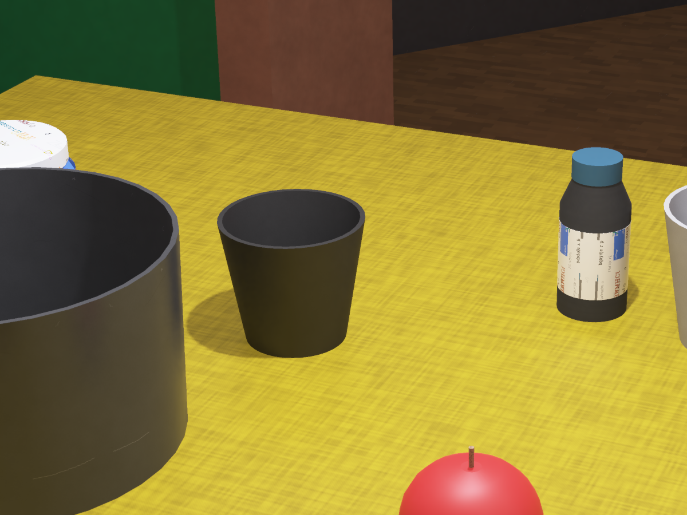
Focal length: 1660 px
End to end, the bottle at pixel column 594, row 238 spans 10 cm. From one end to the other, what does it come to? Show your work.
Physical span = 10.0 cm (your figure)
Answer: 10.0 cm
